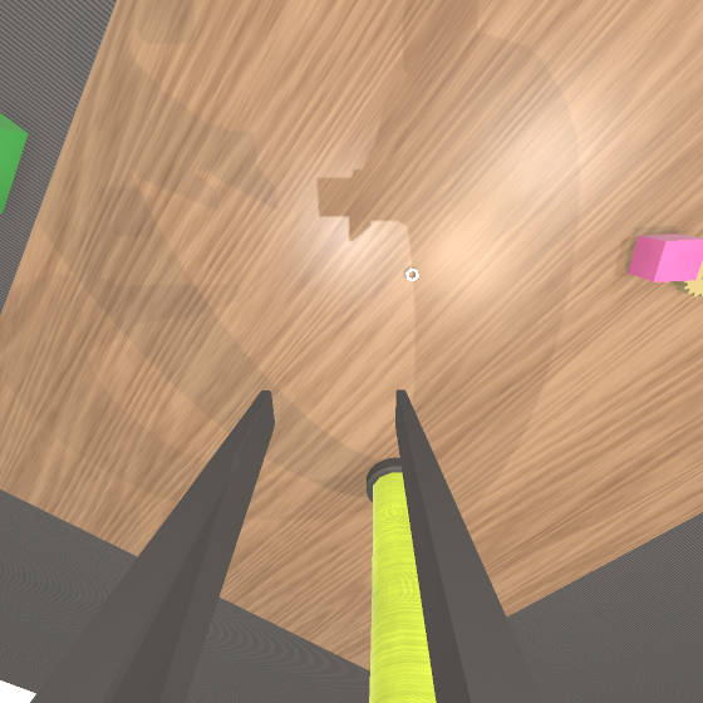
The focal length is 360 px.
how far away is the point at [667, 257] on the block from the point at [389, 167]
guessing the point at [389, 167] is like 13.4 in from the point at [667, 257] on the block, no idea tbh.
Approximately 11 in.
